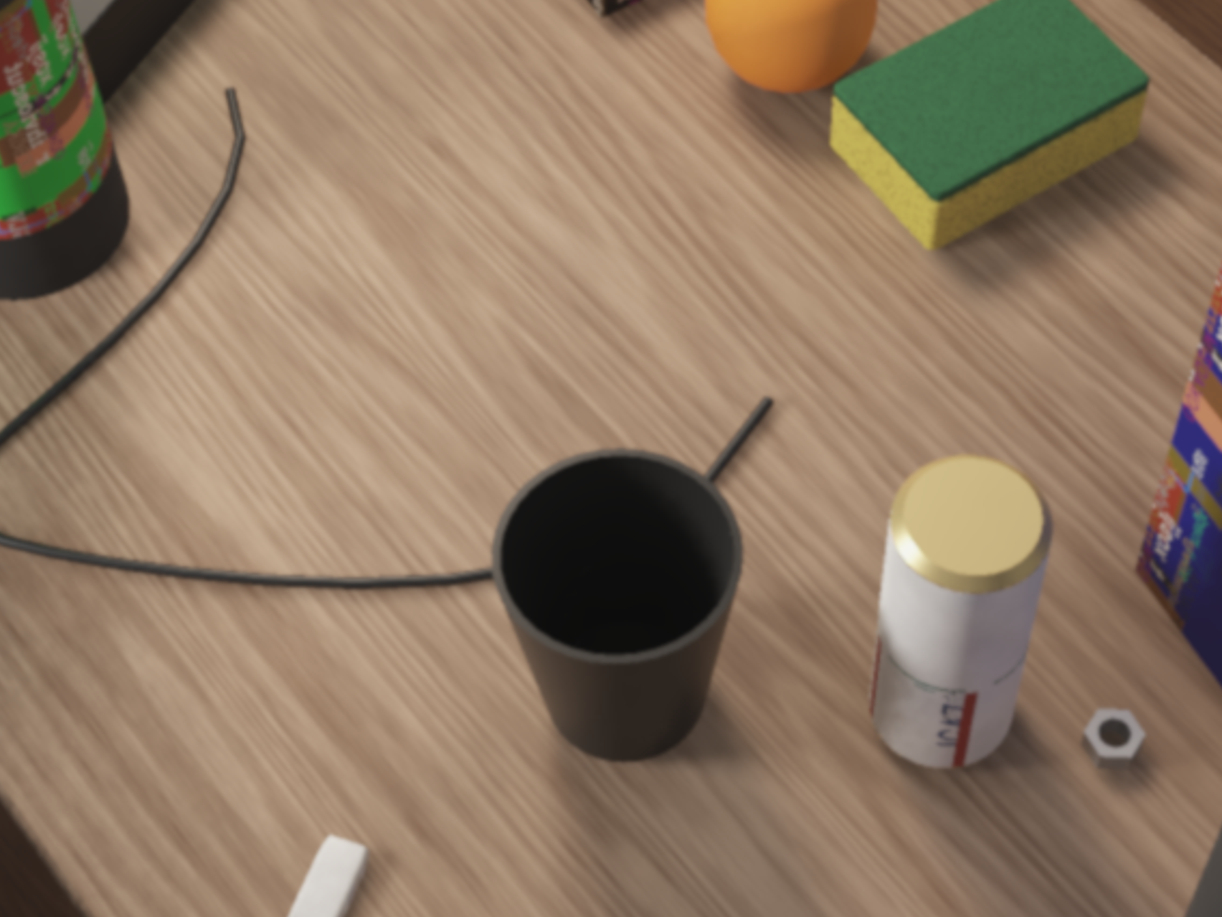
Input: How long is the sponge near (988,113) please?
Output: 0.12 m.
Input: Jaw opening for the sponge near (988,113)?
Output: 0.08 m.
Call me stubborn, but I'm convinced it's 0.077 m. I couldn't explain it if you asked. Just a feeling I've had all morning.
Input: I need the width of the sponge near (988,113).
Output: 0.08 m.
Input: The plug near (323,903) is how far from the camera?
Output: 0.873 m.
